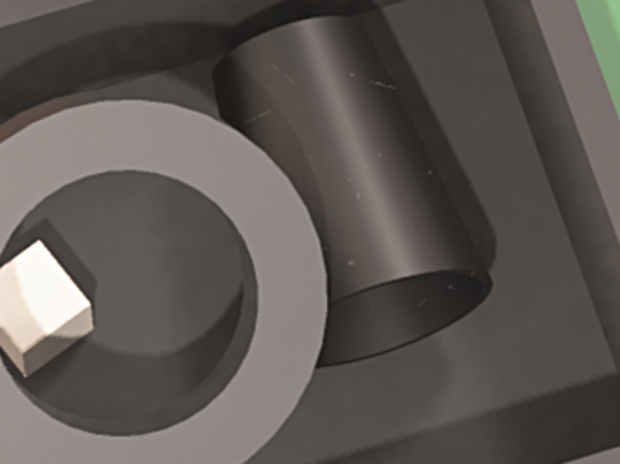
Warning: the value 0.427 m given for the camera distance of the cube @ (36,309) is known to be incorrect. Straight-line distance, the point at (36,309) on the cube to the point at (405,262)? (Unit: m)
~0.116m

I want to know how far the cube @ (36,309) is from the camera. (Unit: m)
I'd estimate 1.249m.

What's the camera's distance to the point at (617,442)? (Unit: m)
1.265m.

